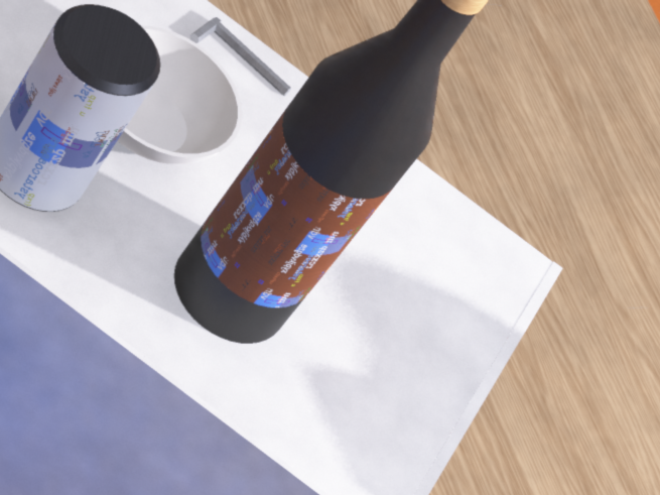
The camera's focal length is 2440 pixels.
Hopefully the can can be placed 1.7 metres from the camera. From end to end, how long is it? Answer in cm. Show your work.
Depth: about 142.5 cm
Endpoints: (11, 198), (128, 16)
Apparent size = sqrt((128 - 11)^2 + (198 - 16)^2) = 216 px
Actual size = depth * apparent size / focal length = 142.5 * 216 / 2440 = 12.6 cm
